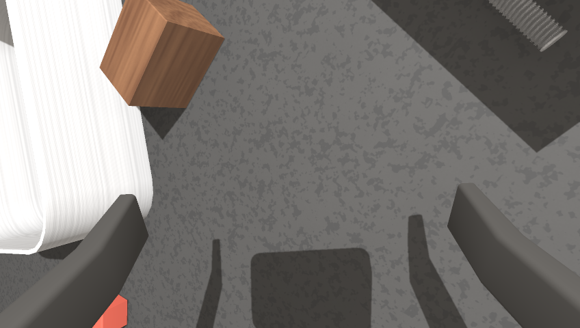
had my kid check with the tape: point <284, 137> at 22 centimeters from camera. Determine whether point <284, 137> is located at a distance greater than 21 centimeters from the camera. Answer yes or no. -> Yes.
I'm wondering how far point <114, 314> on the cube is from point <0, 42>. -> 32 centimeters.
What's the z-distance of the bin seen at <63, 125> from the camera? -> 24 centimeters.
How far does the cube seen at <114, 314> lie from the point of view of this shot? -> 32.4 centimeters.
